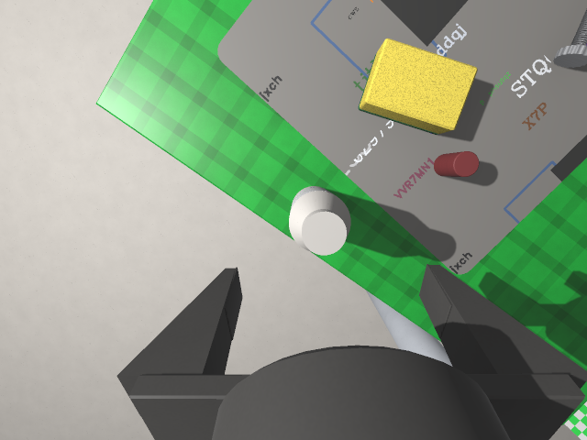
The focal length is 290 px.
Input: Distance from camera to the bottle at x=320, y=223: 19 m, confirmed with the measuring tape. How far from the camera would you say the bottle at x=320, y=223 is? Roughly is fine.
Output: About 19 cm, going by the photo. Is 19 m a typo?
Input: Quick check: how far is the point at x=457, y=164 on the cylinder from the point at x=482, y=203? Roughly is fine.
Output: 8 cm
